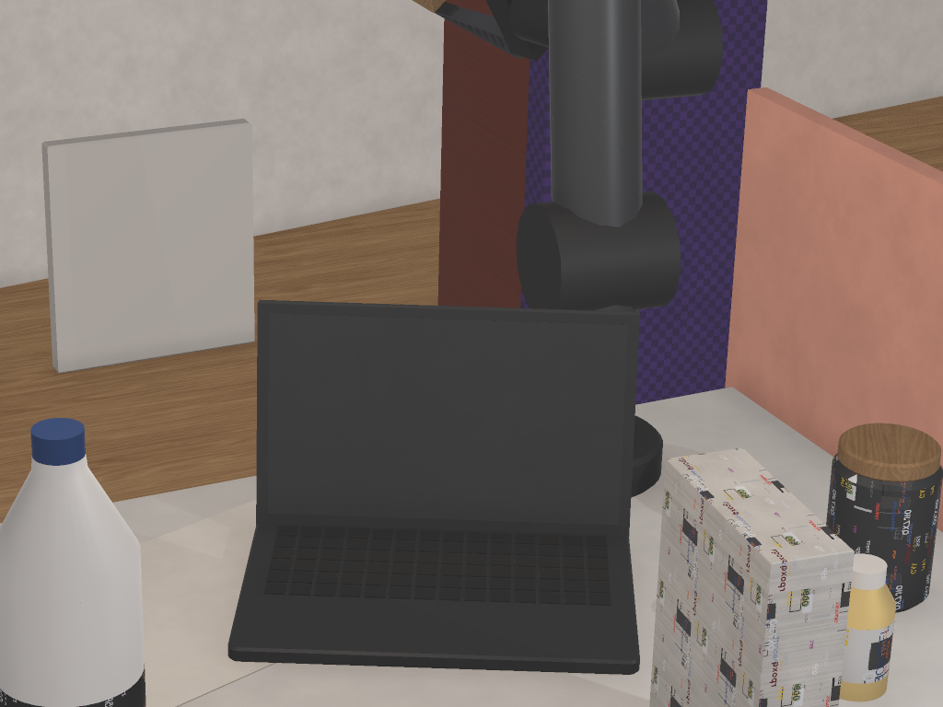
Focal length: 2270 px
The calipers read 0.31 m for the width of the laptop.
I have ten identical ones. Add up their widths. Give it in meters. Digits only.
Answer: 3.1
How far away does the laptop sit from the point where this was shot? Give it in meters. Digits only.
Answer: 1.88
